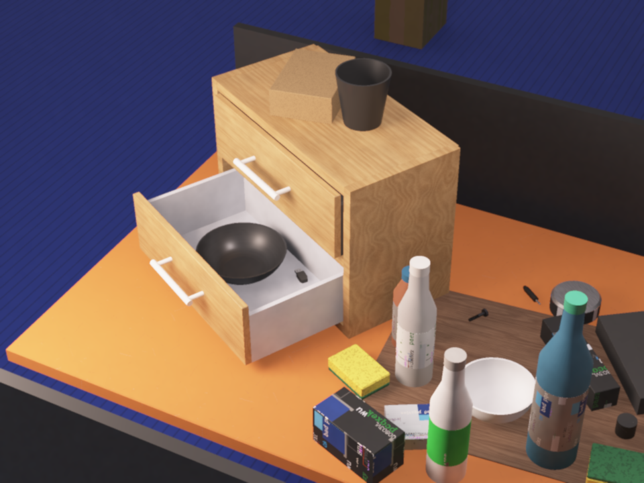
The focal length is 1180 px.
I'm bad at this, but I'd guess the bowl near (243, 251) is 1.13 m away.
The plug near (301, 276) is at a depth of 2.05 m.
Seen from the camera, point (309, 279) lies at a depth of 2.06 m.
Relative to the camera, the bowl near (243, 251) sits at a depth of 2.12 m.
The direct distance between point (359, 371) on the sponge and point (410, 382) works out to 0.08 m.
